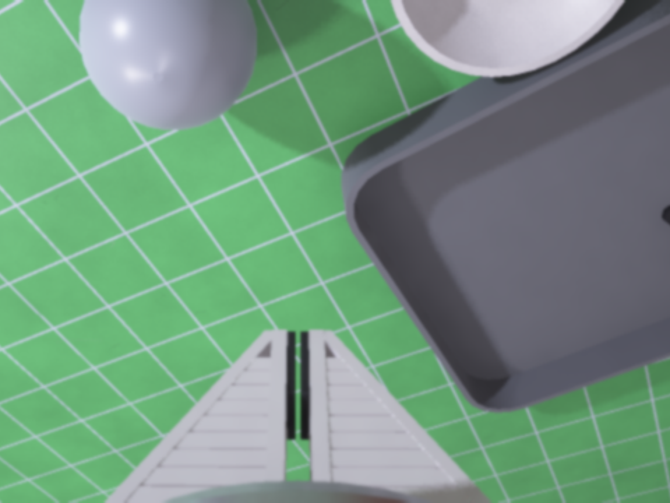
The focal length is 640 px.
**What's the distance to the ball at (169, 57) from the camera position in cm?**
approximately 18 centimeters

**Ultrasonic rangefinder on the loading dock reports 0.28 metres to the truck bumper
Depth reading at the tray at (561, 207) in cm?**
approximately 29.1 centimeters

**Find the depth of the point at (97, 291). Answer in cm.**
approximately 30.5 centimeters

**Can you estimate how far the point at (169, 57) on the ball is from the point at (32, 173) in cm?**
approximately 11.7 centimeters

